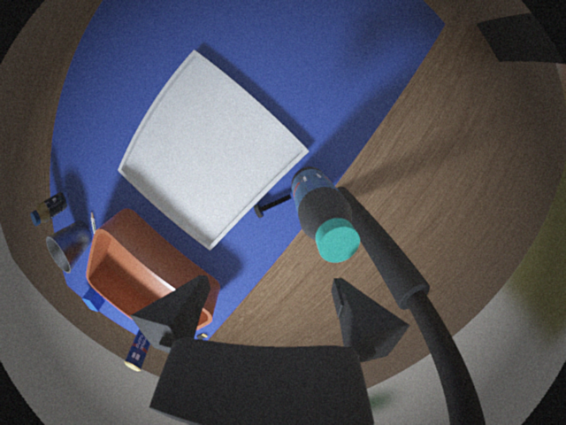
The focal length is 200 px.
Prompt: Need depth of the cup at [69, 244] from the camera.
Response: 21.1 cm

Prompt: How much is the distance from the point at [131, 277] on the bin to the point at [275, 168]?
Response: 38.3 cm

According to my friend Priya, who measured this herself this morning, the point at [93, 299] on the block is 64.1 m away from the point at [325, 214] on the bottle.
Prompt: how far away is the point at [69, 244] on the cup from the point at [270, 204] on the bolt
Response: 39 cm

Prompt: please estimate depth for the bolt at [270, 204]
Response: 25.6 cm

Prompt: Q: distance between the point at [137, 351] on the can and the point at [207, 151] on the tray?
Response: 58.1 cm

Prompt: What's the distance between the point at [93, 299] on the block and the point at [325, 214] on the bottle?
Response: About 64.1 cm, going by the photo. Is 64.1 m a typo?

